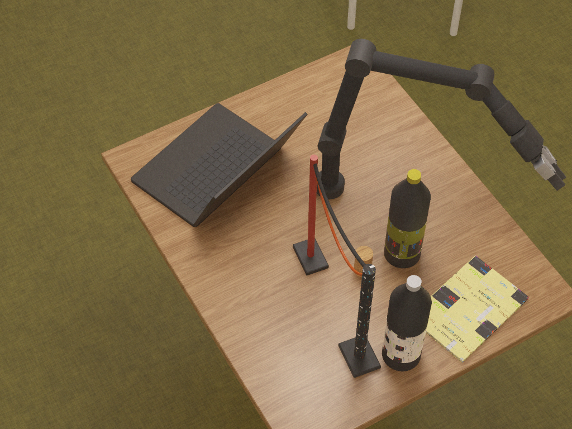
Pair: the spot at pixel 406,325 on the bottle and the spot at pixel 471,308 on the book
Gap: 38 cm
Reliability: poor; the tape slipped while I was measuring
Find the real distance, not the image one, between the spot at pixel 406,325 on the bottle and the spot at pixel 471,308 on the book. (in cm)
about 31 centimetres
